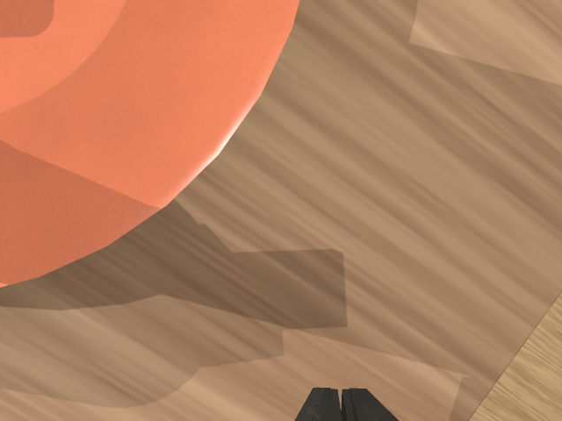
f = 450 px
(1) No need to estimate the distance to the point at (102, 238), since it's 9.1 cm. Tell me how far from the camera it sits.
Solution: 9.1 cm
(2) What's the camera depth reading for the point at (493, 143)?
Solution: 11.3 cm
